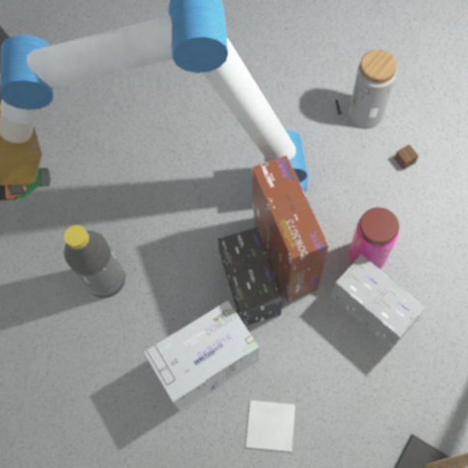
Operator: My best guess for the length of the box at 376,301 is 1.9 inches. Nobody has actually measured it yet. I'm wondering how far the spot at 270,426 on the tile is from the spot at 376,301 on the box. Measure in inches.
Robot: 9.6 inches
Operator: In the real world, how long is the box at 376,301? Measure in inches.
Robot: 4.9 inches
